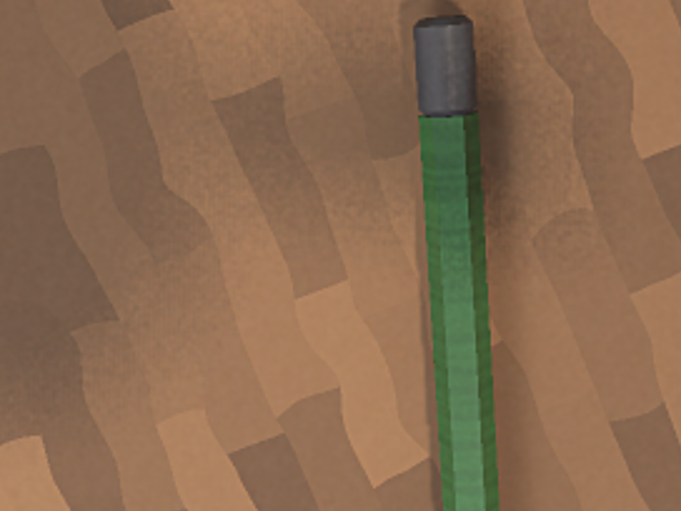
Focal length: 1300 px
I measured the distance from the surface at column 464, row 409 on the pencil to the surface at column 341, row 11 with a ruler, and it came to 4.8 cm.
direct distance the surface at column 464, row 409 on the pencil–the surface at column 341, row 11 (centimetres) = 4.8
